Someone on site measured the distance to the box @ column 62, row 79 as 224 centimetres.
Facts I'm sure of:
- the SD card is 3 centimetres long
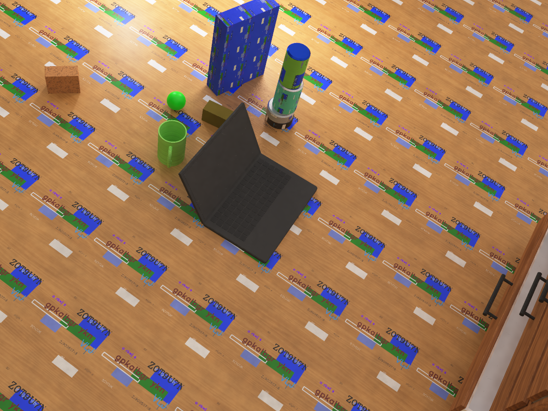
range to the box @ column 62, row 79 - 224 centimetres
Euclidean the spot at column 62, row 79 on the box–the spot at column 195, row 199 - 70 centimetres
